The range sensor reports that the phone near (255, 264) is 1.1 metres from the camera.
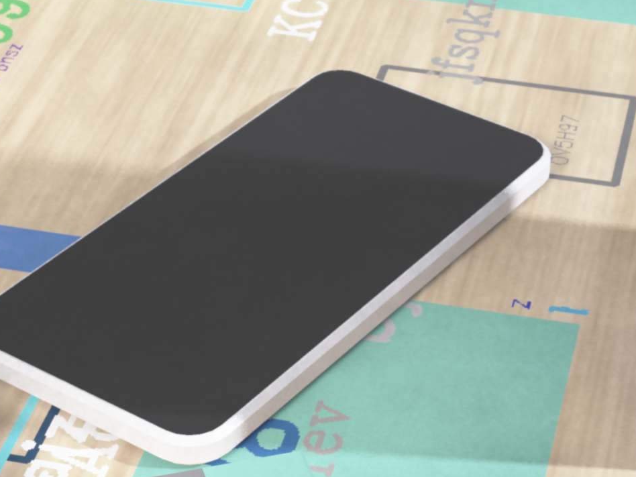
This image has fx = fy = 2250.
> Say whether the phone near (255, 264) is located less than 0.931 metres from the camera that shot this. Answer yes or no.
No
